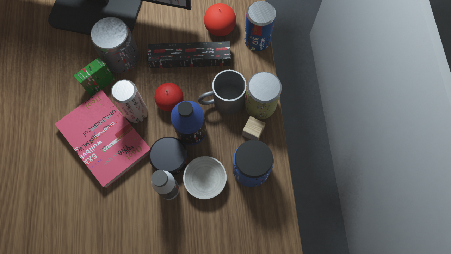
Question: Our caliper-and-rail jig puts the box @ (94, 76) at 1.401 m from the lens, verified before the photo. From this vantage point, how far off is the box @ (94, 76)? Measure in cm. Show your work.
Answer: Distance ≈ 140.1 cm (your figure)
Answer: 140.1 cm
